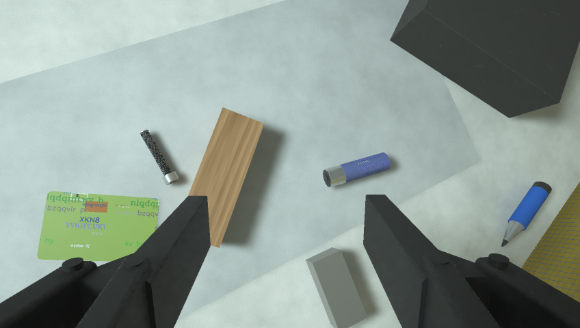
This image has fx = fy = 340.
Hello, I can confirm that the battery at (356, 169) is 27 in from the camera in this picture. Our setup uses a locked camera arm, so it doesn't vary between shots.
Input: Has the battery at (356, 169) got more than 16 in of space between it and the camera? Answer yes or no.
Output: yes
